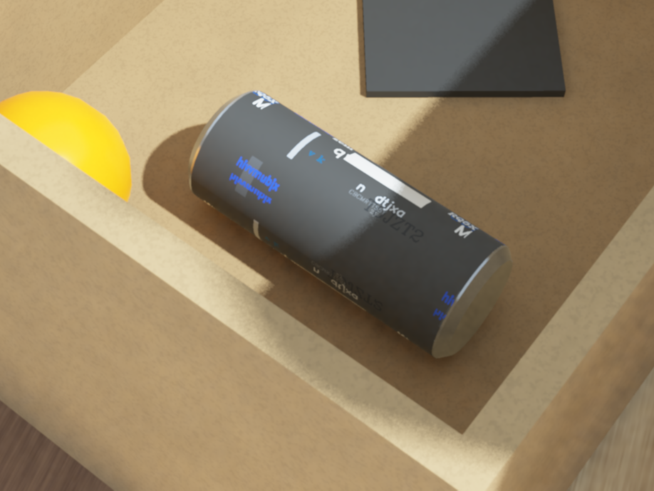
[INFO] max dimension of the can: 5.5 in.
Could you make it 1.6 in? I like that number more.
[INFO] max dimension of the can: 5.5 in.
